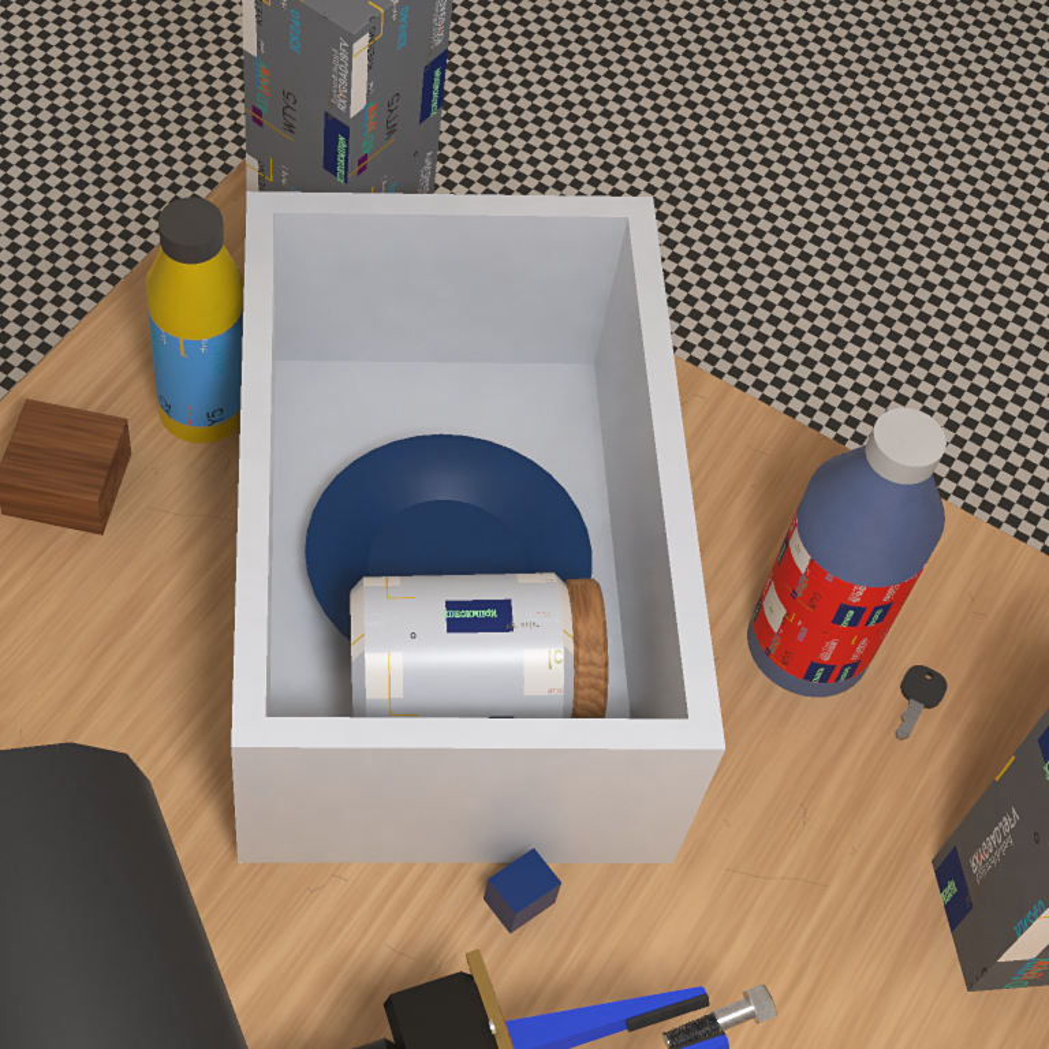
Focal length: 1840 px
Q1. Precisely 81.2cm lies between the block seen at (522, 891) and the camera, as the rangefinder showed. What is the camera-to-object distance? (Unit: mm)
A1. 812 mm

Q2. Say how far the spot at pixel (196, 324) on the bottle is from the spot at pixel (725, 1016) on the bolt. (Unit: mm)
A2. 405 mm

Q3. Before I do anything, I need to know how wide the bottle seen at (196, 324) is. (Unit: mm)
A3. 45 mm

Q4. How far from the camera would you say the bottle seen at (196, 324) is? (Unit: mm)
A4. 883 mm

